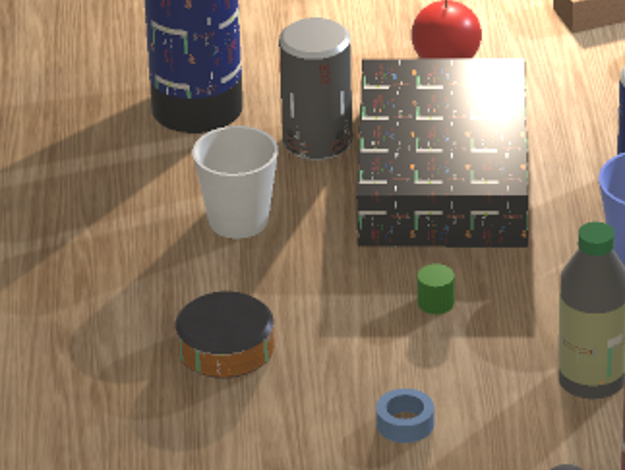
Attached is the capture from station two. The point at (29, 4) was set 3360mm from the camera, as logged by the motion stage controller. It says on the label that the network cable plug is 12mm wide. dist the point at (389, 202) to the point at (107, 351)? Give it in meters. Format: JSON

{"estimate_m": 0.29}

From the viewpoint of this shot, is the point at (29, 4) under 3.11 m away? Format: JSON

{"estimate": false}

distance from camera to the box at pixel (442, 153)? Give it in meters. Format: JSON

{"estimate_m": 3.04}

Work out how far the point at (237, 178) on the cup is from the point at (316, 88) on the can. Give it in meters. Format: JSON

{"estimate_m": 0.14}

